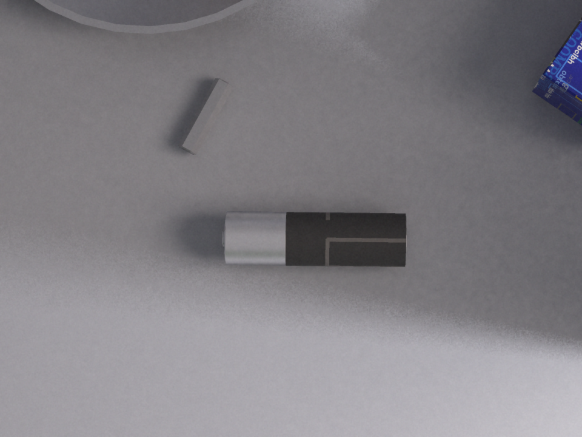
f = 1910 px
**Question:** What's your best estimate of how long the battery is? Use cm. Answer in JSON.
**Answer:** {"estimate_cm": 7.1}

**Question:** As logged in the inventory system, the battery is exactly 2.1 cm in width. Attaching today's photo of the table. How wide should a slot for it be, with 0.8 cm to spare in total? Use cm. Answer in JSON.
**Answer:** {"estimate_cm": 2.9}

